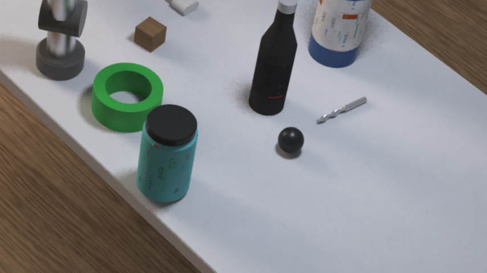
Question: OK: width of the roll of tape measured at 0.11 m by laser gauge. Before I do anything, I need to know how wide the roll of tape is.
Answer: 0.11 m

